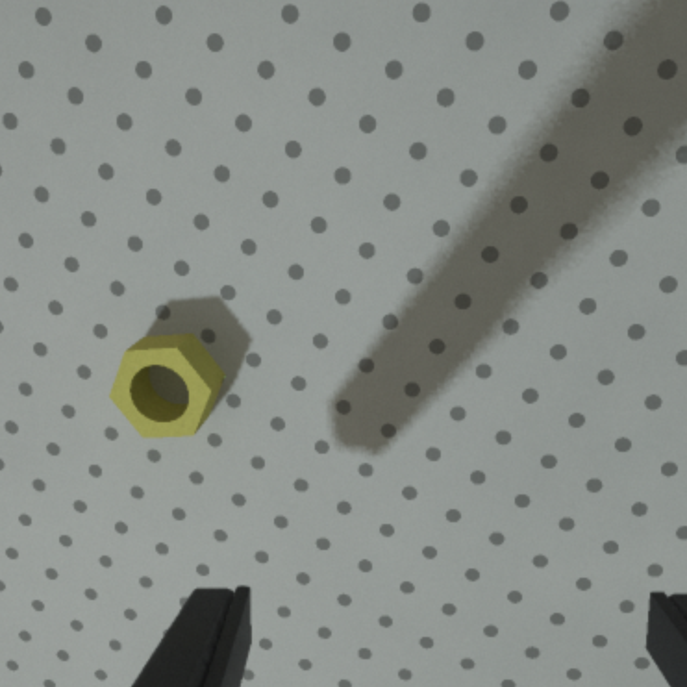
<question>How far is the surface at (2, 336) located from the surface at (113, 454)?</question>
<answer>3 cm</answer>
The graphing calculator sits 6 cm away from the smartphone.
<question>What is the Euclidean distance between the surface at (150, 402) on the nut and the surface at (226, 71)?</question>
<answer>6 cm</answer>
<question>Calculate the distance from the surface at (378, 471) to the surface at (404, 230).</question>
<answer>4 cm</answer>
